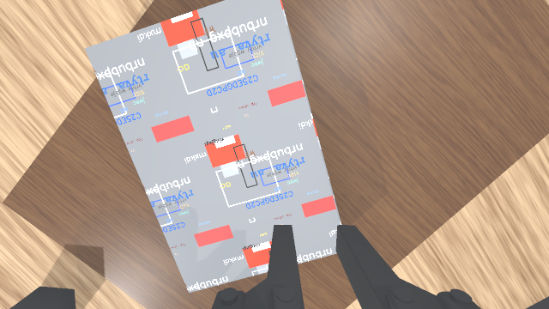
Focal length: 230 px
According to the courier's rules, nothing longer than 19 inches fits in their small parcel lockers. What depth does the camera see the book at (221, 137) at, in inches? approximately 6 inches
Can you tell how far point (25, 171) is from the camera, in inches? approximately 8 inches
